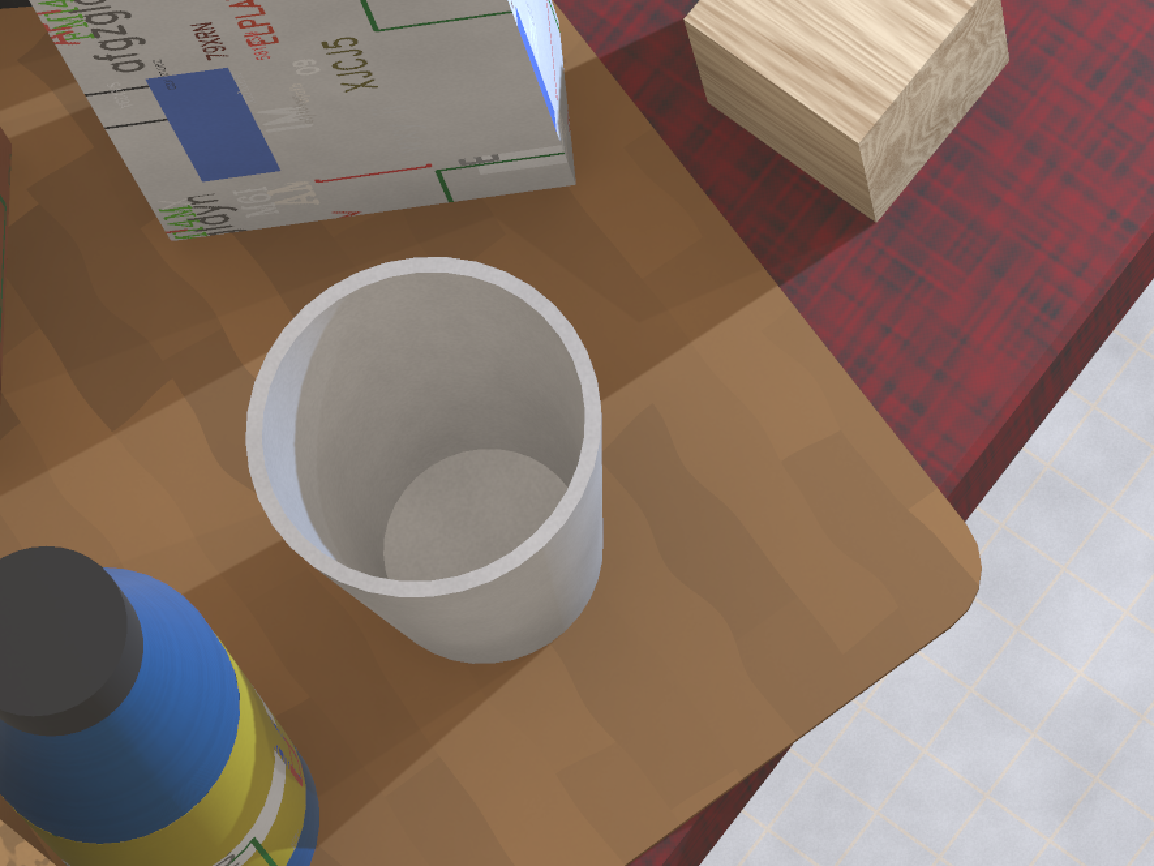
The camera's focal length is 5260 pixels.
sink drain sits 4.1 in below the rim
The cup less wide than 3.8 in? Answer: yep
